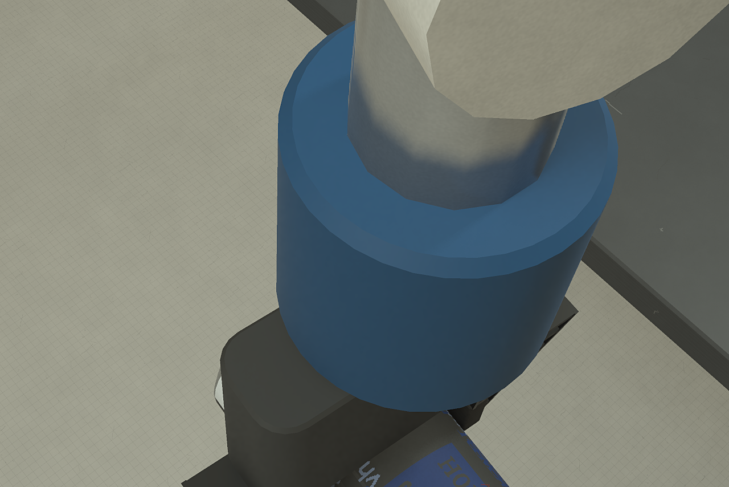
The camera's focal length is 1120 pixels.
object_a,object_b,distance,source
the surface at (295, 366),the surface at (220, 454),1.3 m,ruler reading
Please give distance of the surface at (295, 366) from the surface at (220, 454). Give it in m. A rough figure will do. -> 1.3 m.
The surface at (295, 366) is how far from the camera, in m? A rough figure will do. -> 0.29 m.
